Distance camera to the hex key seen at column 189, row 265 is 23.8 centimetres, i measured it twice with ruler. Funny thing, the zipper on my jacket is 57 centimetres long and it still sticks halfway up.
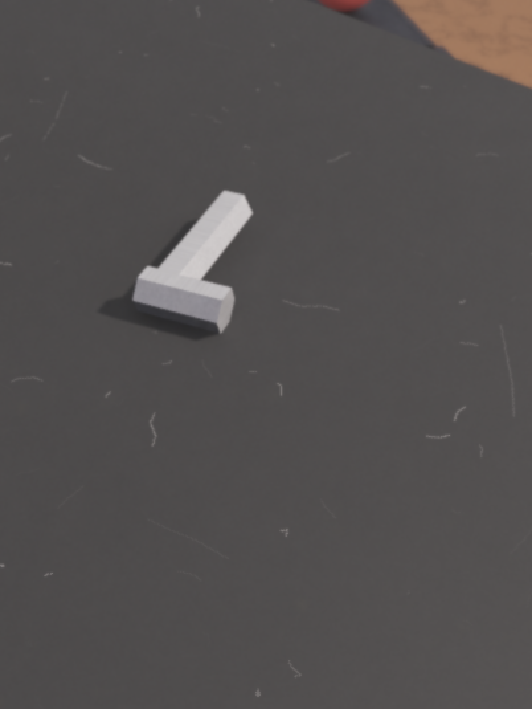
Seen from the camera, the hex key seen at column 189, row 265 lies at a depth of 23.8 centimetres.
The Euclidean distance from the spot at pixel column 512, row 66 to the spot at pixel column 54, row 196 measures 385.5 centimetres.
